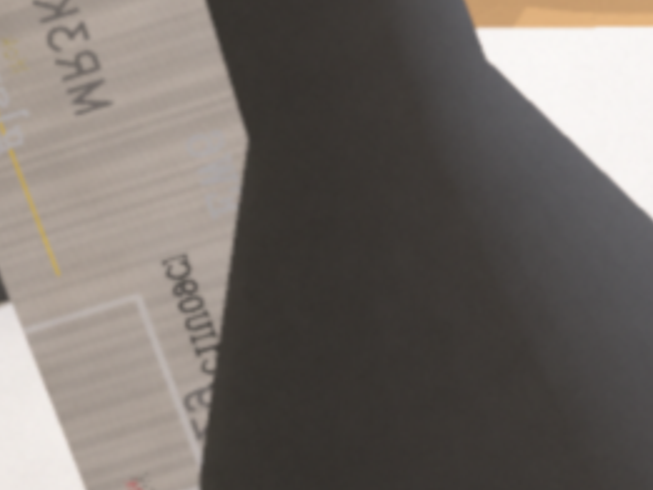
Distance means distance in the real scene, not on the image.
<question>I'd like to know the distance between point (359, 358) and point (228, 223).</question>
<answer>Roughly 190 mm.</answer>
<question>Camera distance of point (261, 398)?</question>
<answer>Roughly 773 mm.</answer>
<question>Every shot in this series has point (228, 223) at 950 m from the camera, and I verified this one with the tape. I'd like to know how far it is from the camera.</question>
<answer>About 950 mm, going by the photo. Is 950 m a typo?</answer>
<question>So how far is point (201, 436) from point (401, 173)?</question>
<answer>Roughly 222 mm.</answer>
